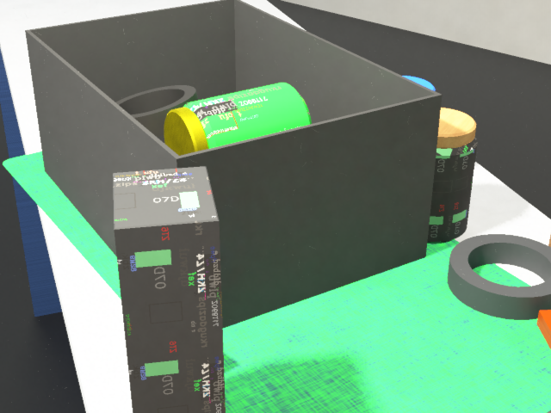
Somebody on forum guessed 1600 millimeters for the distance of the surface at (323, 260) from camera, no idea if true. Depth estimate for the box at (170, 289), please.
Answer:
approximately 519 millimeters
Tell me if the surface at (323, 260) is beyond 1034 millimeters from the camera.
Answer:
no
